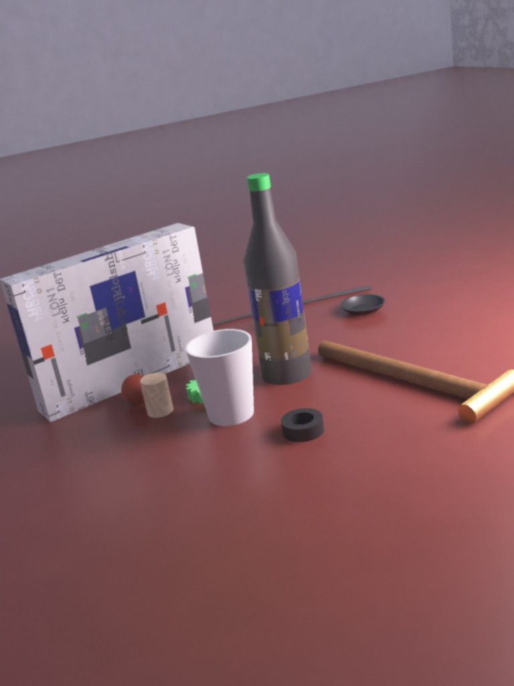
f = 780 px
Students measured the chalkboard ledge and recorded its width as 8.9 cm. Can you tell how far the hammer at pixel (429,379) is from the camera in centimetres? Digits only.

105.8

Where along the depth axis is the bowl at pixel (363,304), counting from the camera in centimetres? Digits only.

138.1

